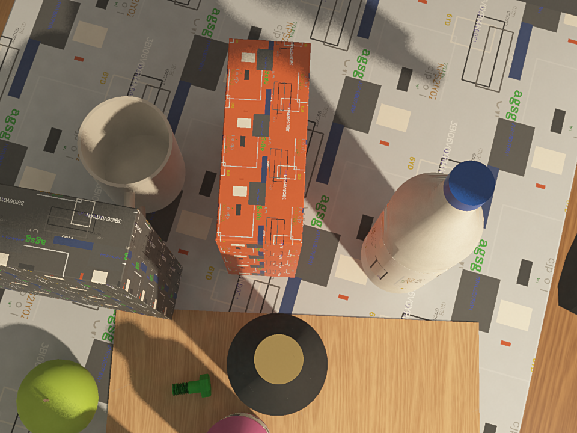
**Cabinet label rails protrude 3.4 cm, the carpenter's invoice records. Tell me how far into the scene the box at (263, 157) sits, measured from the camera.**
61.8 cm

